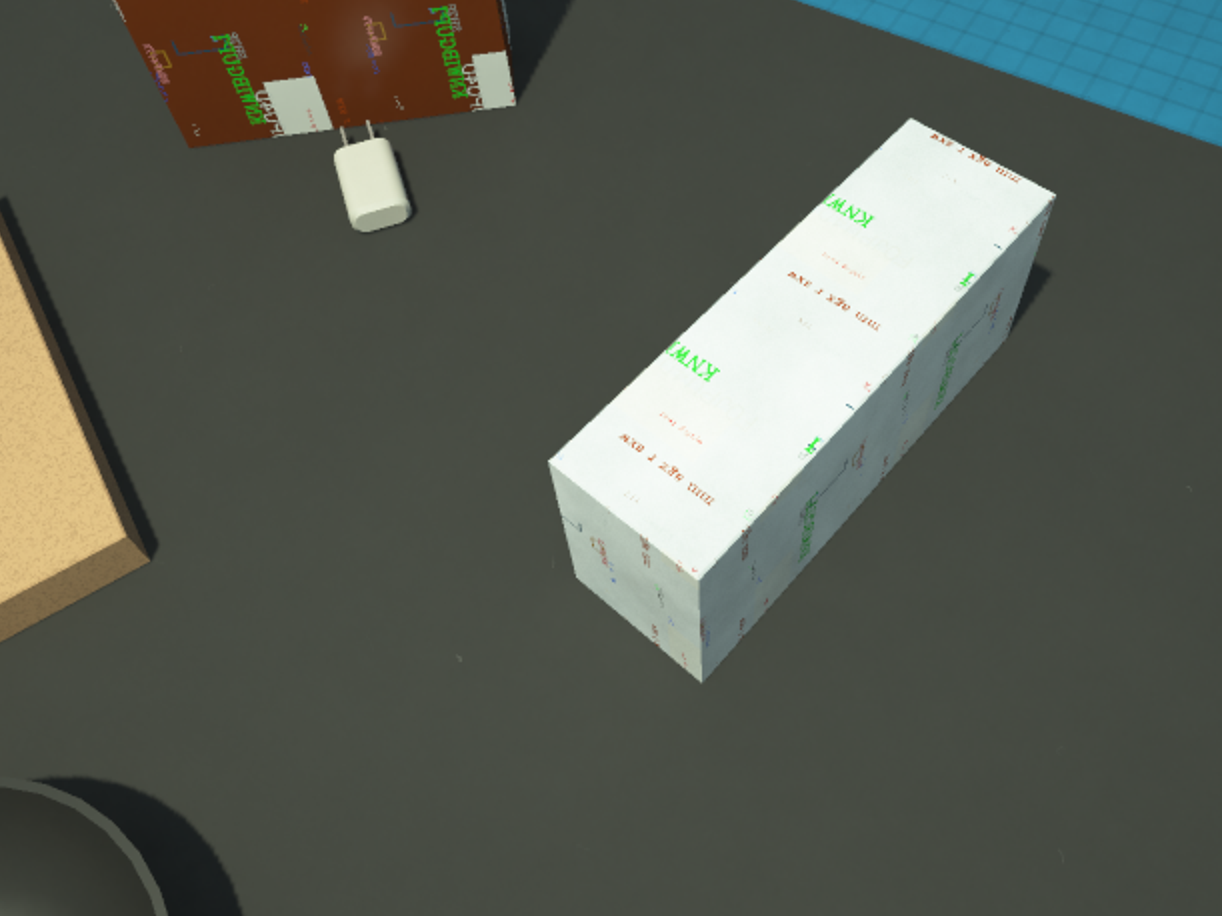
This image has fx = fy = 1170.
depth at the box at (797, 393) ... 366 mm
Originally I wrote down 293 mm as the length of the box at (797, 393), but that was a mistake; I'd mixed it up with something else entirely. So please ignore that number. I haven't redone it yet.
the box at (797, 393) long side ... 206 mm
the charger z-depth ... 527 mm
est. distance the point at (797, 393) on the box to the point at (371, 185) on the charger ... 251 mm
